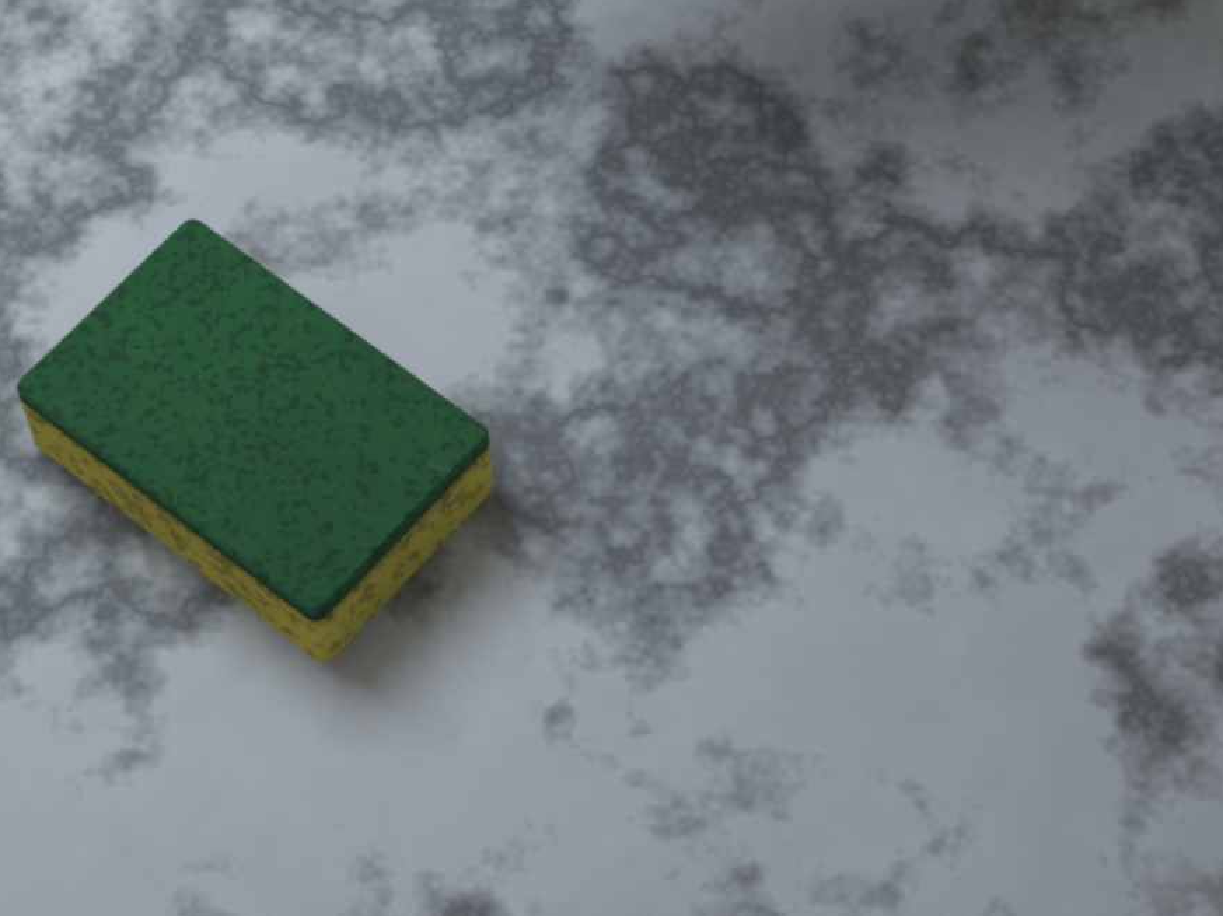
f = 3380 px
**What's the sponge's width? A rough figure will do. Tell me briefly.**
It's about 7 cm across.

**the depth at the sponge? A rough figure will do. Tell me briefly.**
It's about 83 cm away.

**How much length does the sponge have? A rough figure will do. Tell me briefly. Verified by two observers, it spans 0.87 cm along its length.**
About 11 cm, going by the photo. Is 0.87 cm a typo?

